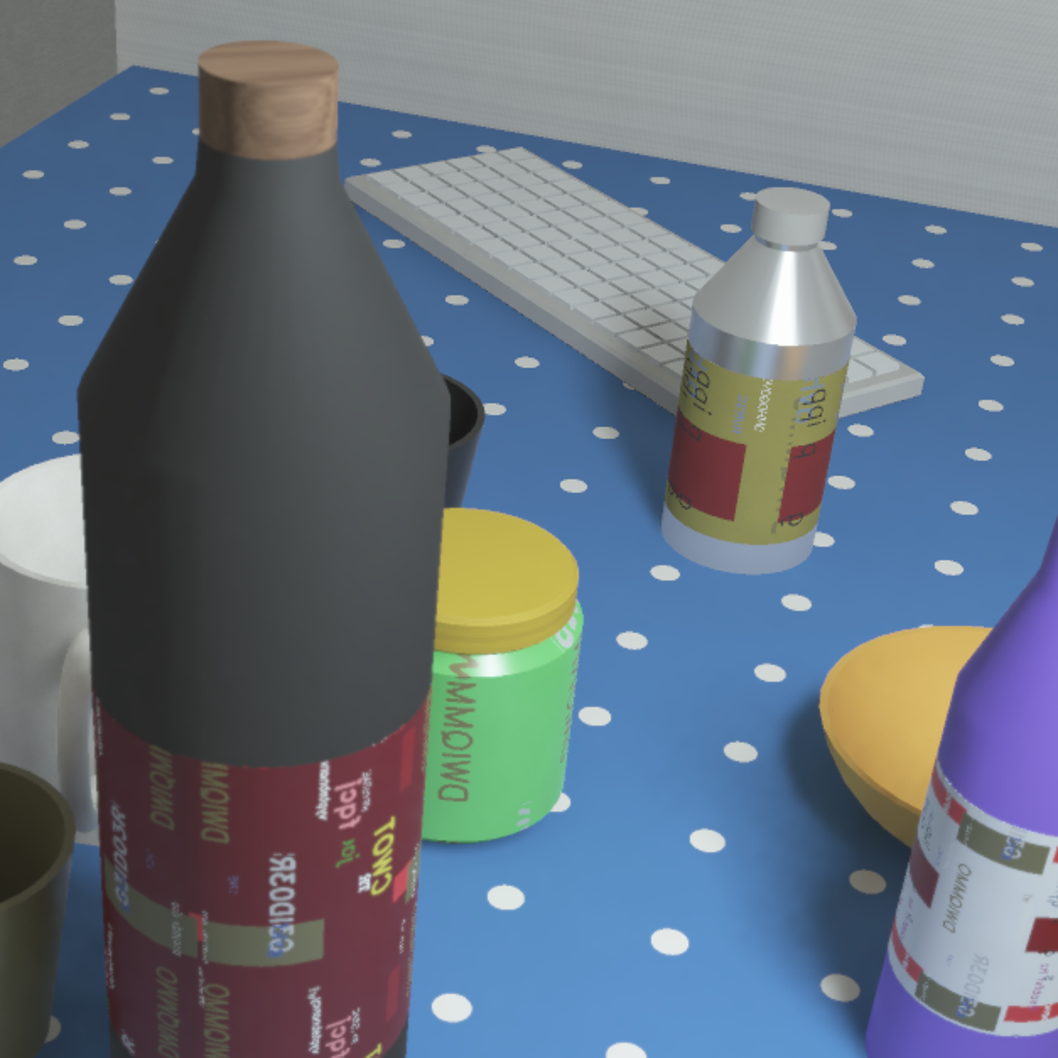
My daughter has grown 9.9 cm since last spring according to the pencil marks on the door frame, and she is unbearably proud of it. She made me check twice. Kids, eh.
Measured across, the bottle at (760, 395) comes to 6.7 cm.
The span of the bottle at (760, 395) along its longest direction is 16.3 cm.
